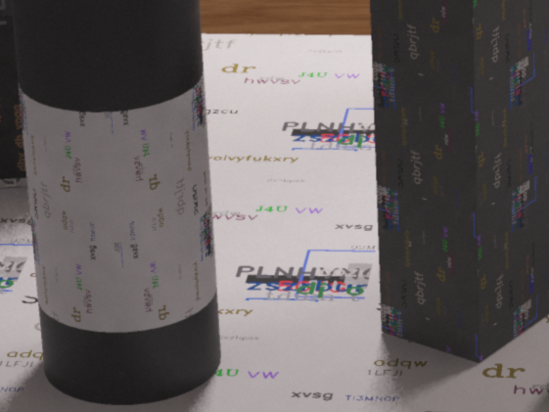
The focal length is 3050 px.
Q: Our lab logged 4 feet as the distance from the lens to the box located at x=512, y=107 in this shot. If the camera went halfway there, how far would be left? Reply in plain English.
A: It works out to 2 feet.
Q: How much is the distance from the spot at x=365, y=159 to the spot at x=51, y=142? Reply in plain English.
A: Straight line: 1 foot.
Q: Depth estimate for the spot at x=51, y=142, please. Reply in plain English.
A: Depth: 4 feet.
